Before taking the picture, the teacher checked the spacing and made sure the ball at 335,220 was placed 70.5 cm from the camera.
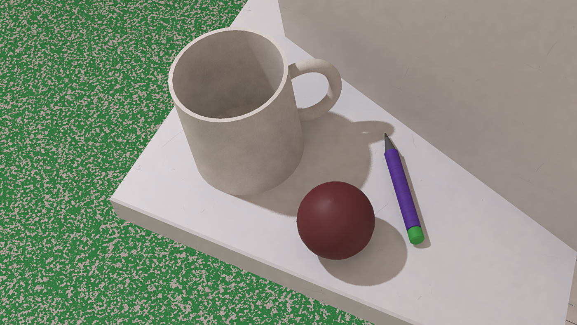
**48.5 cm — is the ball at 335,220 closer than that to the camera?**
No

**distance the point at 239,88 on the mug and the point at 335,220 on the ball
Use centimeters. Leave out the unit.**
15.5

